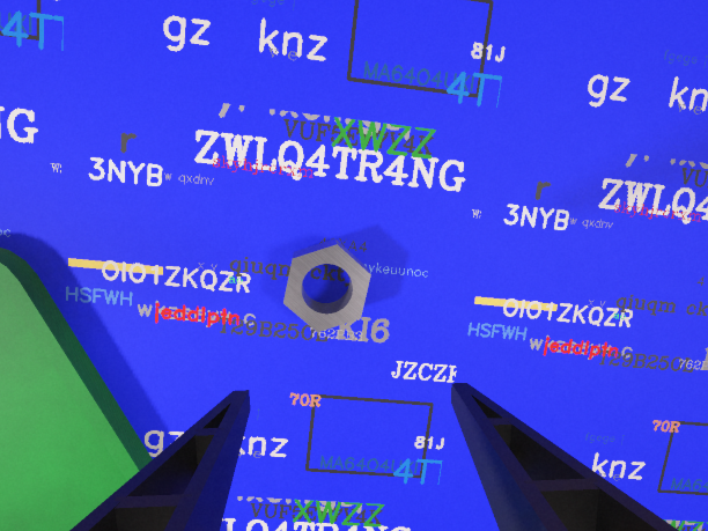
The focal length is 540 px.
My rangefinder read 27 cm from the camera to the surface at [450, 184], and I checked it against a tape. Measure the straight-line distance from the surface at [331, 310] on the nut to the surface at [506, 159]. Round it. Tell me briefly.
It comes to 12 cm.
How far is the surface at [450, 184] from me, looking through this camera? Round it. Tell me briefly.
27 cm.
